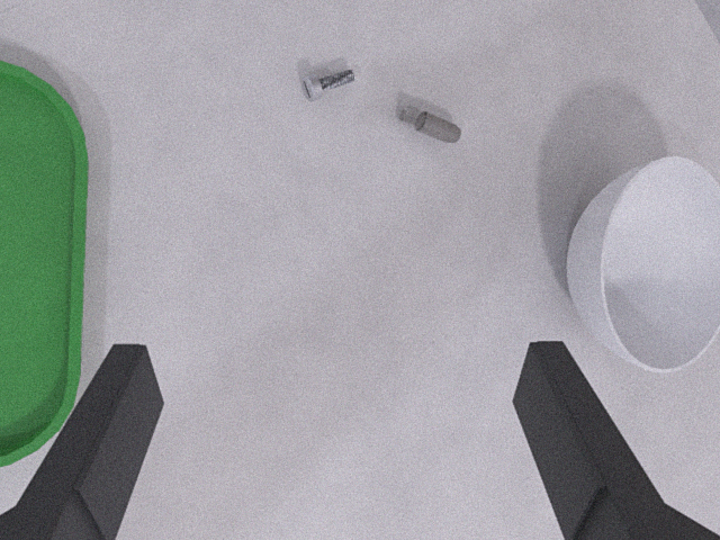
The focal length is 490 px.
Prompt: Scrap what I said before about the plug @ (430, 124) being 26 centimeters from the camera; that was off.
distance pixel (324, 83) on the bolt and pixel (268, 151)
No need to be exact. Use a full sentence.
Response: A straight line from pixel (324, 83) on the bolt to pixel (268, 151) would be 6 centimeters long.

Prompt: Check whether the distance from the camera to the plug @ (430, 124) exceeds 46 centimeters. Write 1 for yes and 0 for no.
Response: 0

